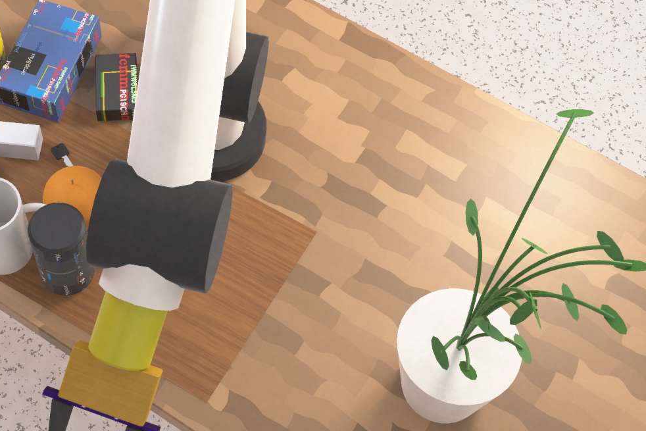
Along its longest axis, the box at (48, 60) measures 0.15 meters.
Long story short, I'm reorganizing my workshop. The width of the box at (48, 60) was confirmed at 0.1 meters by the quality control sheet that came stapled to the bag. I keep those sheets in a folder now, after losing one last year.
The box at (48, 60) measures 0.1 meters across.
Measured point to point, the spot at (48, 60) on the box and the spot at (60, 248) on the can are 0.34 meters apart.
